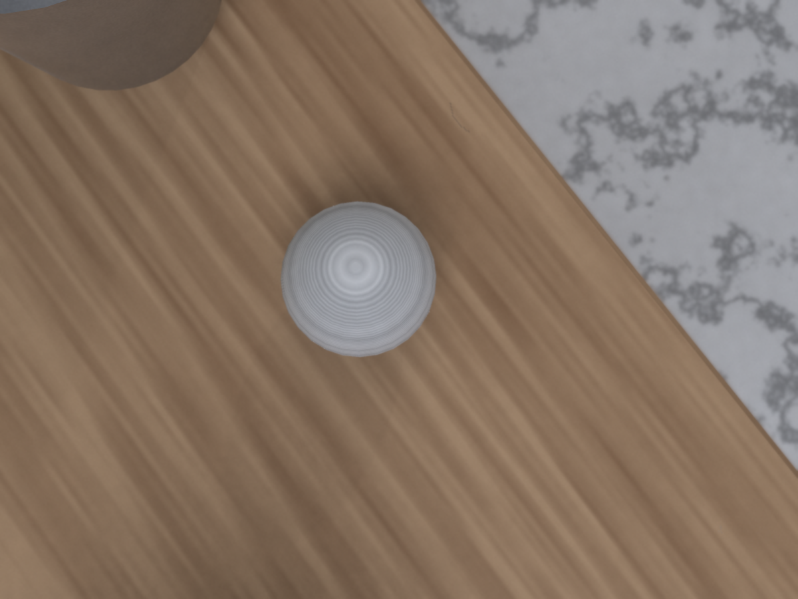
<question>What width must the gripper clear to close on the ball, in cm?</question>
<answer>Approximately 3.8 centimeters</answer>
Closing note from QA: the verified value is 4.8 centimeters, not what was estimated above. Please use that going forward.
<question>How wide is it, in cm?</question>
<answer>4.8 centimeters</answer>
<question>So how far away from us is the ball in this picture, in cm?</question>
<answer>Approximately 32.2 centimeters</answer>
